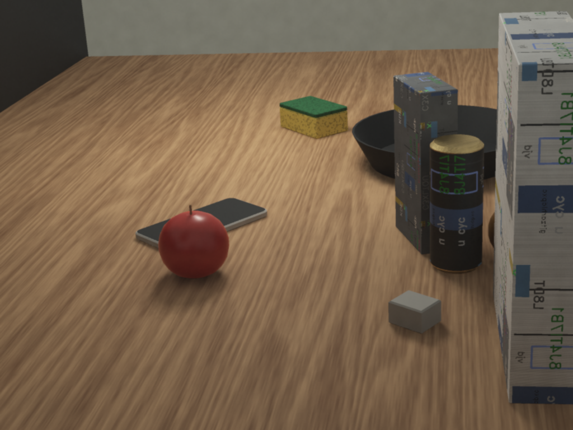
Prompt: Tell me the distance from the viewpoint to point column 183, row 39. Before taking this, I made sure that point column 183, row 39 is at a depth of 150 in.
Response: 150 in

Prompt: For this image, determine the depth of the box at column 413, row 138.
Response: ~42.8 in

